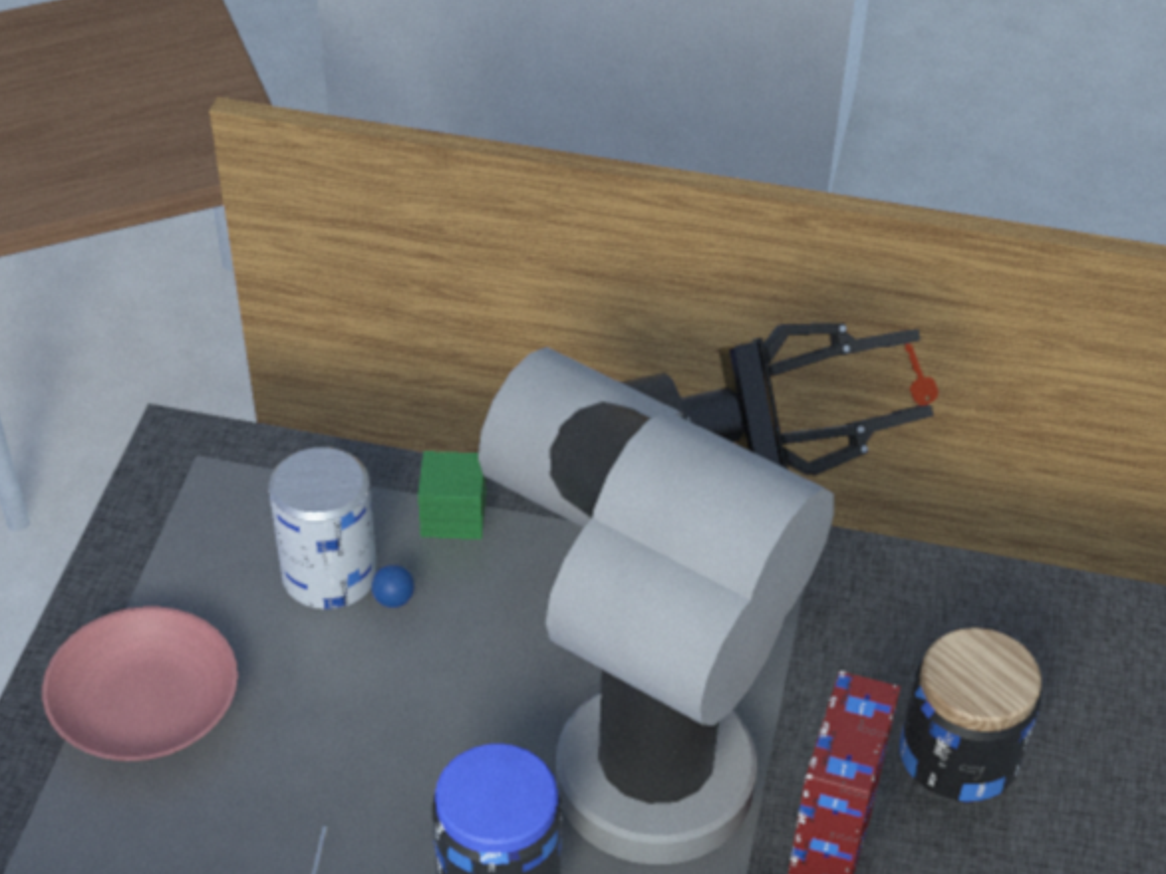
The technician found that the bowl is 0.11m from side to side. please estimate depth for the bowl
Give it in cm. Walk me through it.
Physical size ≈ 11.0 cm, as given
Endpoints: (44, 684), (235, 684)
Apparent size = 235 − 44 = 191 px
Focal length ≈ 2070 px
Distance from the camera = focal length × physical size / apparent size = 2070 × 11.0 / 191 = 119.2 cm
